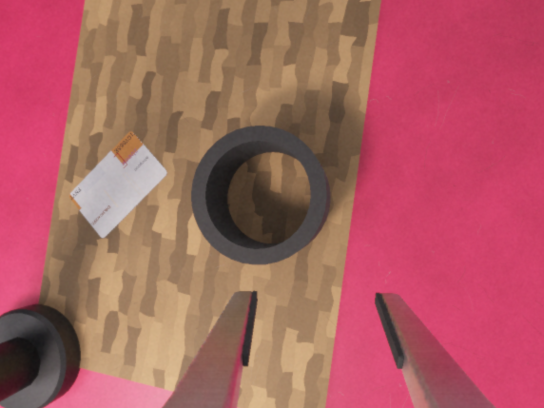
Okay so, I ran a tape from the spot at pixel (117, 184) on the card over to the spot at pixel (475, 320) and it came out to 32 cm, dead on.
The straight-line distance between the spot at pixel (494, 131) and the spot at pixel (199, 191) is 23 cm.
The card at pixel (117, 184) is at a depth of 34 cm.
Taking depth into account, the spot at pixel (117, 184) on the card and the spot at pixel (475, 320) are 32 cm apart.
